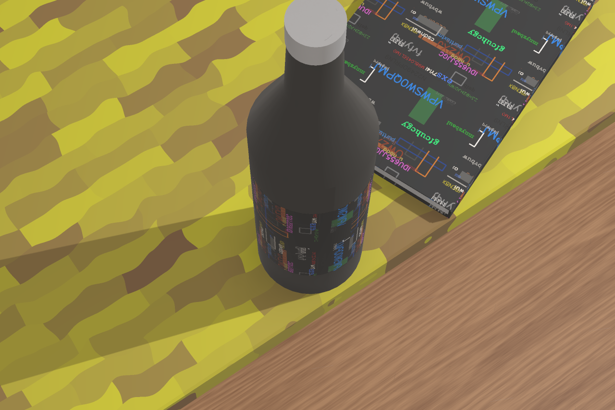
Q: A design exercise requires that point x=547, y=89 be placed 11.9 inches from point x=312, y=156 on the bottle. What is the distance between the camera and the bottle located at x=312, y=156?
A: Approx. 23.7 inches
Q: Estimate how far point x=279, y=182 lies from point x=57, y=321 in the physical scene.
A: Approx. 9.7 inches
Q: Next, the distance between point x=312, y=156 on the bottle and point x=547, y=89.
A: Approx. 12.6 inches
